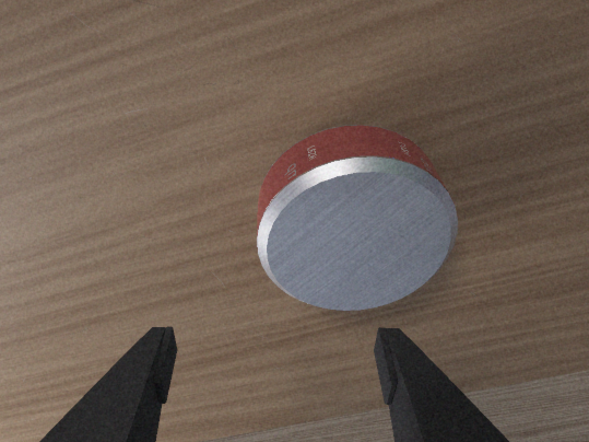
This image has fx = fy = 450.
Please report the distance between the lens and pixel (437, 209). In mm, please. 180 mm
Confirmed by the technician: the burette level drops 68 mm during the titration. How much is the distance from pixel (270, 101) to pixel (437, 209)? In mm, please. 80 mm
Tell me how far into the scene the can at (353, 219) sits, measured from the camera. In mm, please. 182 mm
